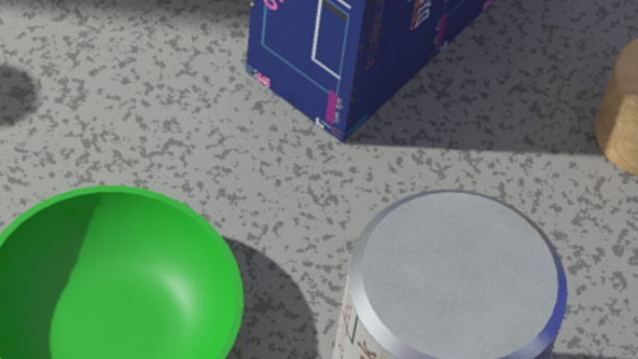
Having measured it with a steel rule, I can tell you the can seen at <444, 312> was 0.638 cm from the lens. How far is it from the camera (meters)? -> Roughly 0.638 m. The 0.638 cm figure must have the wrong number or unit.
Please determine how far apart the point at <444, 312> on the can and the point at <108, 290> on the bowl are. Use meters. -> 0.17 m
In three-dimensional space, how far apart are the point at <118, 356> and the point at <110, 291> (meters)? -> 0.029 m
